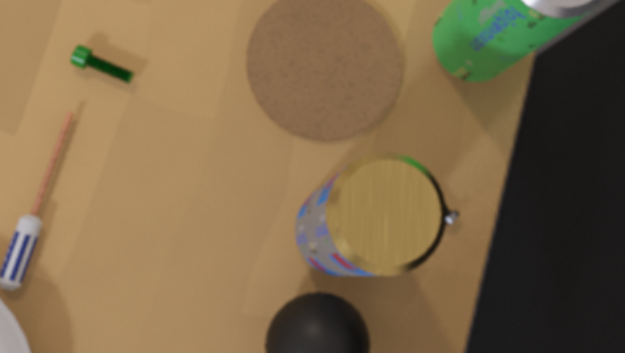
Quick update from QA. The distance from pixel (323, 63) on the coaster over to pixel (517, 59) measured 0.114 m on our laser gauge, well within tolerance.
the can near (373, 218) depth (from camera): 0.331 m
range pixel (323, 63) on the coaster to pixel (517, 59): 0.114 m
